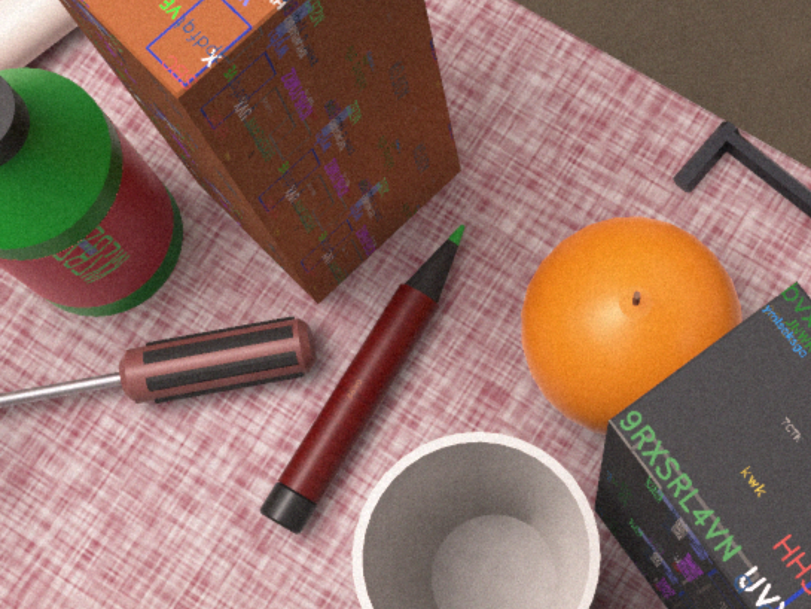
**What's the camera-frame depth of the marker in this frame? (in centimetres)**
54 cm

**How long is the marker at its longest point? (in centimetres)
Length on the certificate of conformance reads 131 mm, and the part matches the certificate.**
13.1 cm

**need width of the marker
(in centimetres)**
1.7 cm

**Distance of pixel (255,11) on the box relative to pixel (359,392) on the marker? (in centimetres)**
20.4 cm

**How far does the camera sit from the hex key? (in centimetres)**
57.2 cm

